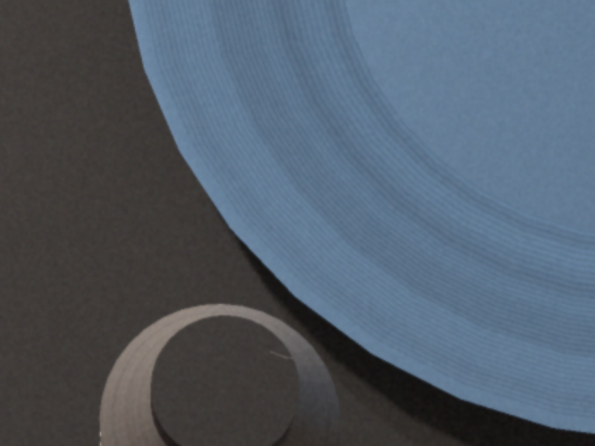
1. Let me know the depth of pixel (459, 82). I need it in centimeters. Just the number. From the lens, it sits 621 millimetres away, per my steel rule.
62.1
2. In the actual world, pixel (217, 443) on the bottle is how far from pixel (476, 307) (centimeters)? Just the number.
12.4
